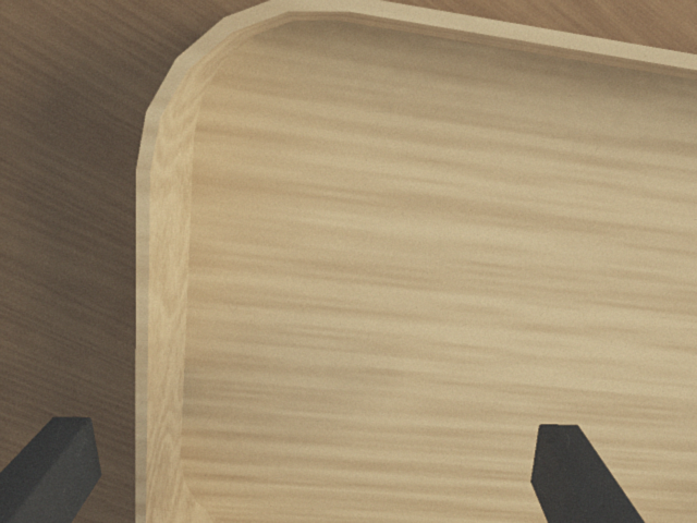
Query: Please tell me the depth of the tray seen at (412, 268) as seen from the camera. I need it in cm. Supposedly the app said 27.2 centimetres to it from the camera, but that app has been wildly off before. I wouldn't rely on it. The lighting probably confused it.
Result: 15.9 cm
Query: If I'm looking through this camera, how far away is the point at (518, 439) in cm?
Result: 18.6 cm
